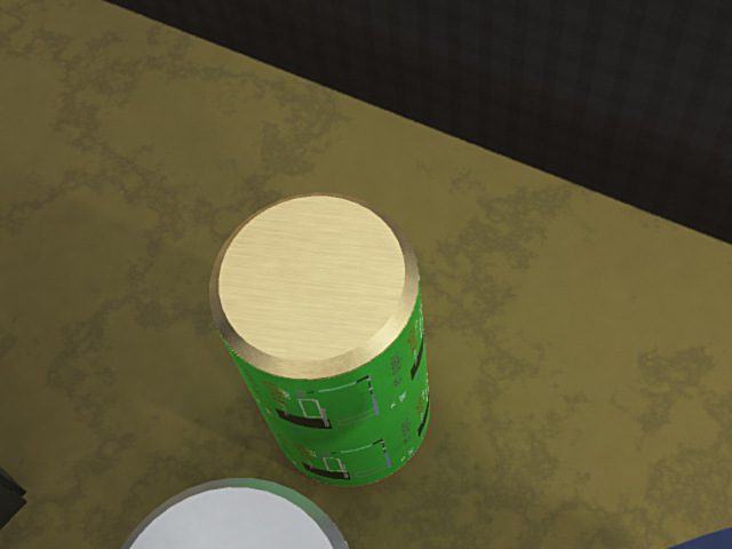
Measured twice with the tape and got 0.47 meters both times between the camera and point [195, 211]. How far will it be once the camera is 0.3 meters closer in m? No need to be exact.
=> It works out to 0.17 meters.
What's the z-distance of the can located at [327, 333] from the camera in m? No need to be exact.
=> 0.29 meters from the camera.
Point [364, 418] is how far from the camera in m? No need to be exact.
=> 0.32 meters from the camera.
